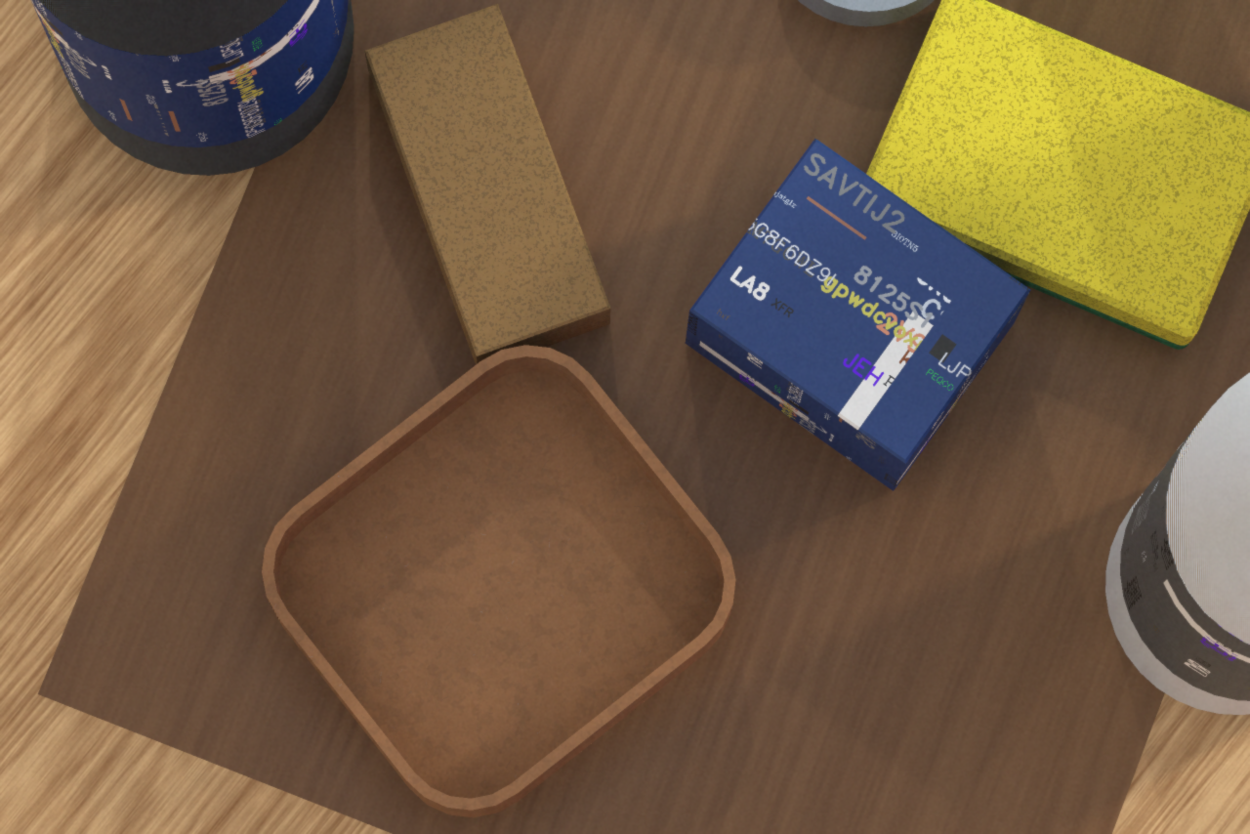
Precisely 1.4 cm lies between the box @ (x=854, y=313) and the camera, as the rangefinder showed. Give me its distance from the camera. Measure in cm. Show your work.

1.4 cm can't be right, so I'll go by the picture.
Real size ≈ 7.7 cm
Endpoints: (744, 236), (964, 392)
Apparent size = sqrt((964 - 744)^2 + (392 - 236)^2) = 270 px
Focal length ≈ 4950 px
Depth = focal length * real size / apparent size = 4950 * 7.7 / 270 = 141.2 cm
